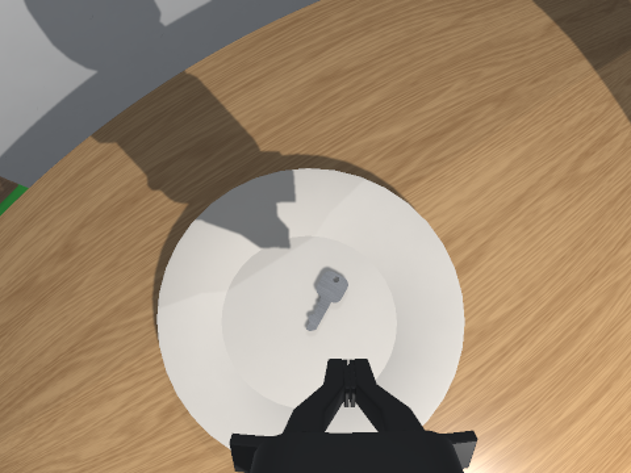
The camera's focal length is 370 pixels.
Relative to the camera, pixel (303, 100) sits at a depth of 28 centimeters.
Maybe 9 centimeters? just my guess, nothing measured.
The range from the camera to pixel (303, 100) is 28 centimeters.
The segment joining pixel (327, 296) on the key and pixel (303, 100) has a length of 15 centimeters.
